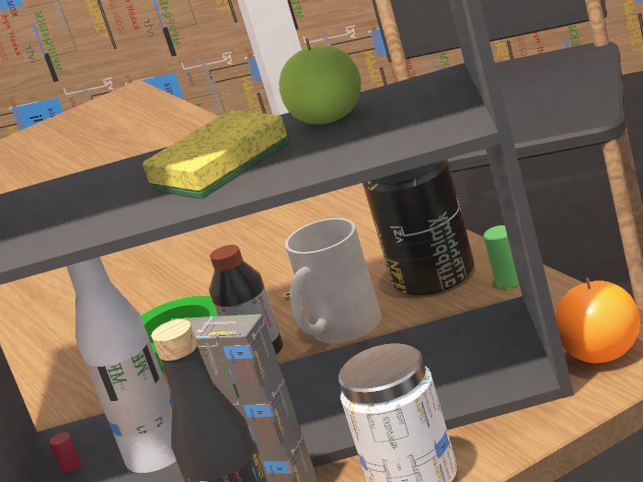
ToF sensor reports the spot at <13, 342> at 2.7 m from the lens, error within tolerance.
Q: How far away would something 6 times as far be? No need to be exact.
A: 16.2 m
